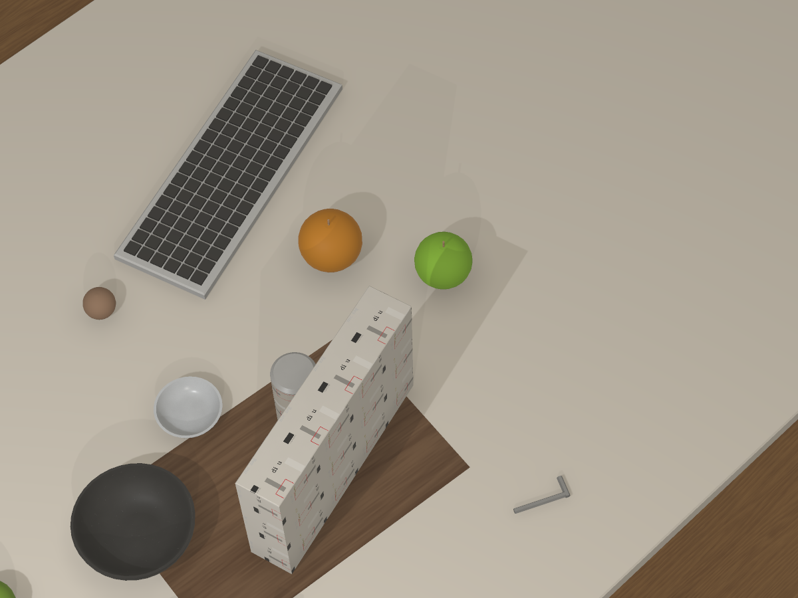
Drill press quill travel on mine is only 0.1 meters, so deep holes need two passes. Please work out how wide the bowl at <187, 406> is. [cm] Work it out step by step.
Depth ≈ 208.2 cm
Opposite edges: (153, 407), (221, 407)
Size in the image = 221 − 153 = 68 px
Focal length ≈ 1770 px
Real size = depth × size in the image / focal length = 208.2 × 68 / 1770 = 8.0 cm
